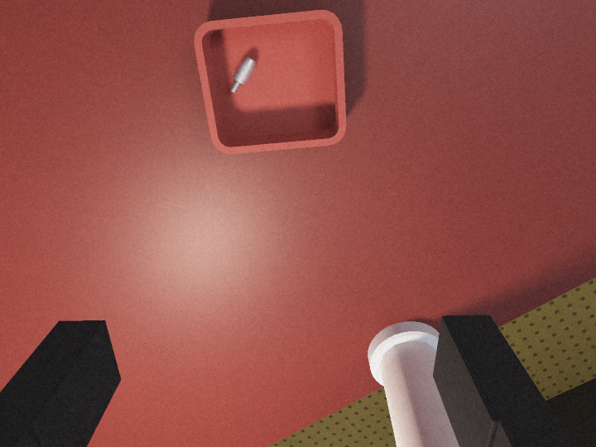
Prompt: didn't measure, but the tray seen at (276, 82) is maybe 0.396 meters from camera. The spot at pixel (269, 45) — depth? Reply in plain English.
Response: That's 0.347 meters.

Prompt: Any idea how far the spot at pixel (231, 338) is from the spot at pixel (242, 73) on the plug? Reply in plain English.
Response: 0.293 meters or so.

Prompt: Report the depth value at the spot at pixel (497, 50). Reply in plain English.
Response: Maybe 0.352 meters.

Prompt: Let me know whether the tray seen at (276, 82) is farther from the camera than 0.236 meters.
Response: yes

